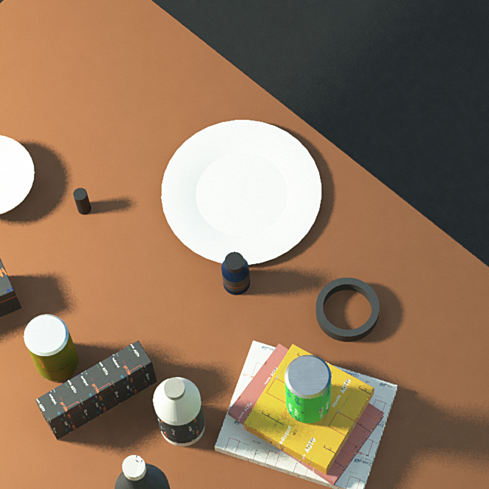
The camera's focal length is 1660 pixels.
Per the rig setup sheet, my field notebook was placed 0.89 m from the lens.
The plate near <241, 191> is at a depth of 2.6 m.
